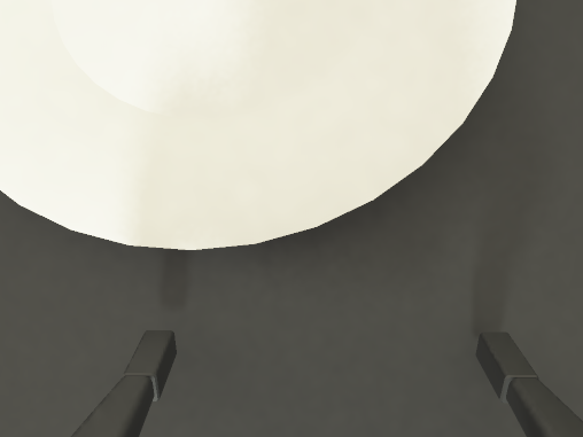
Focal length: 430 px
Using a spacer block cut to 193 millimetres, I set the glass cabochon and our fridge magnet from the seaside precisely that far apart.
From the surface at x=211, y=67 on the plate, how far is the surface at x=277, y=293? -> About 94 millimetres, straight-line.
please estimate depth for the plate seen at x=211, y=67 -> Maybe 174 millimetres.
